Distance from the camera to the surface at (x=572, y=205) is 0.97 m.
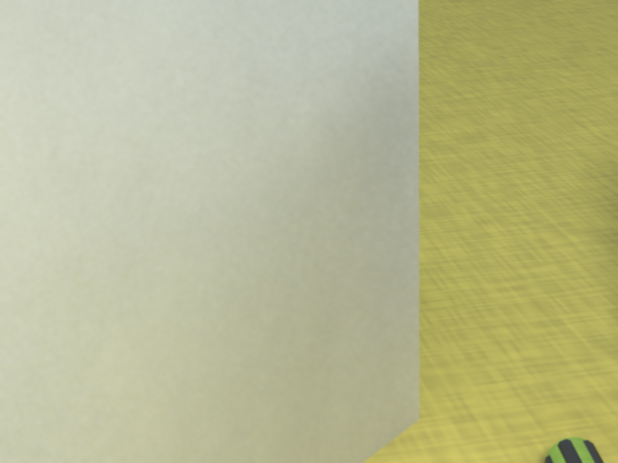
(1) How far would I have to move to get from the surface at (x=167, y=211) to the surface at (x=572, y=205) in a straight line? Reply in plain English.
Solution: 0.583 m
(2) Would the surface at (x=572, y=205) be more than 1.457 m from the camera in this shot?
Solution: nope
